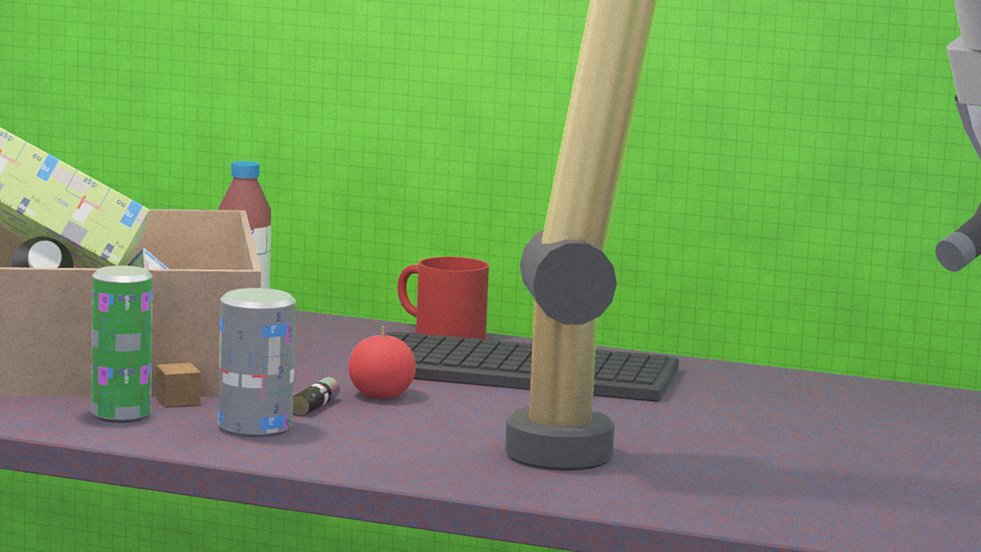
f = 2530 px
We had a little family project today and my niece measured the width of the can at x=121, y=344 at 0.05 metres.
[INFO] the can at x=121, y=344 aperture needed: 0.05 metres
